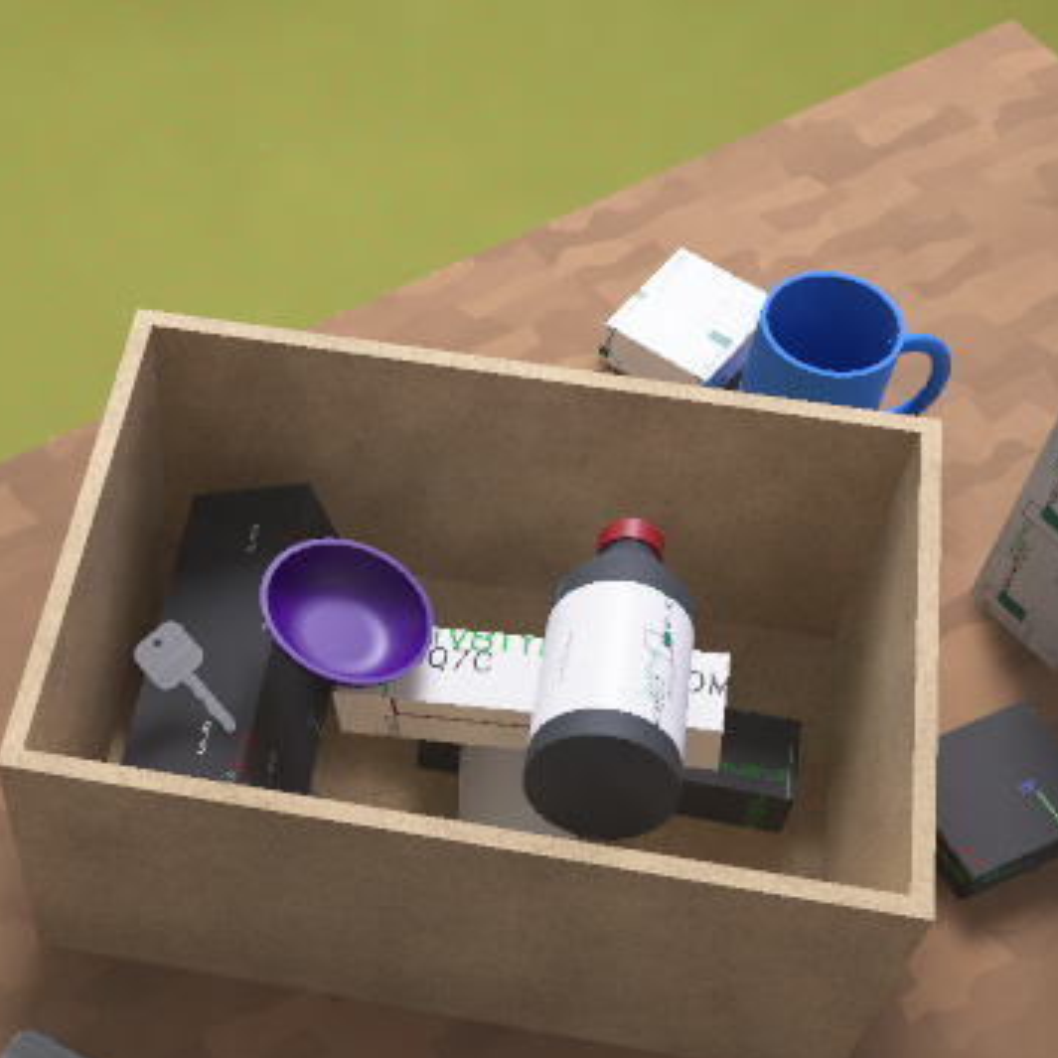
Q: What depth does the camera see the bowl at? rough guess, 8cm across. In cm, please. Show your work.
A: Real size ≈ 8.2 cm
Edge pixels: (266, 573), (424, 652)
Apparent size = √((424 − 266)² + (652 − 573)²) = 177 px
Focal length ≈ 1960 px
Depth = focal length × real size / apparent size = 1960 × 8.2 / 177 = 90.8 cm
